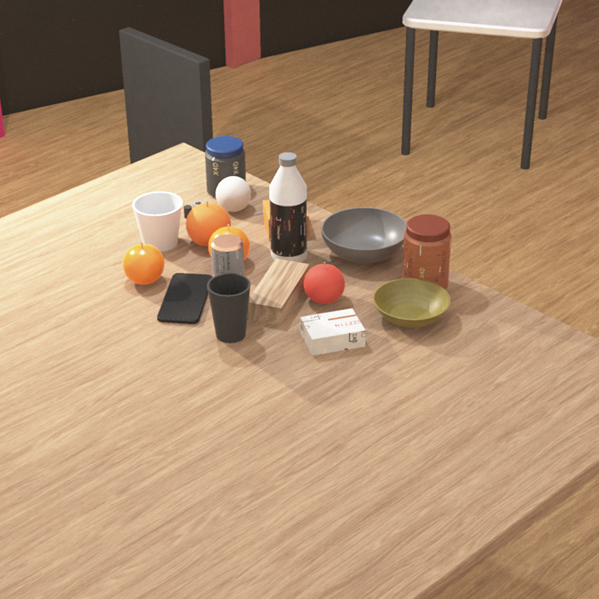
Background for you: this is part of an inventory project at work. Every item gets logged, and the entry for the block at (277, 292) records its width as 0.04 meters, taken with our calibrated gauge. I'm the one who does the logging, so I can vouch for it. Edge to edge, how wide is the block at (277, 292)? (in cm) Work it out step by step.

Actual size ~ 4.0 cm (your figure)
There's nothing to calculate: the width is 4.0 cm.
